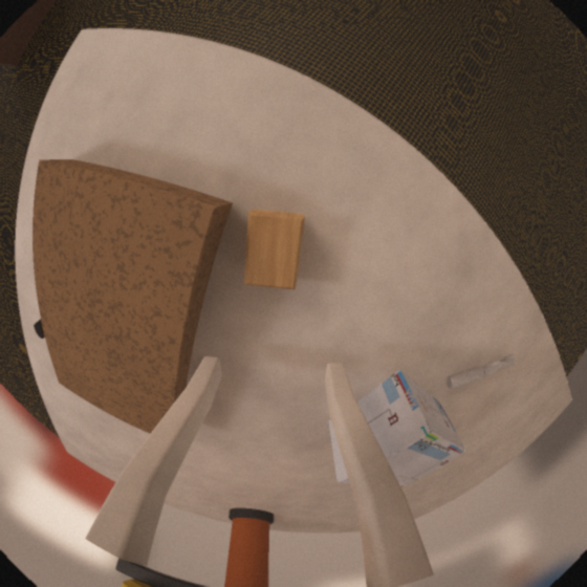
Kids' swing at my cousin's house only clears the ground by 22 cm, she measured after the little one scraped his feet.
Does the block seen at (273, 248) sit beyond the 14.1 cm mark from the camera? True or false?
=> false
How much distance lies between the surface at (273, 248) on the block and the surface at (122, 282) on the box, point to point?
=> Straight line: 7.9 cm.
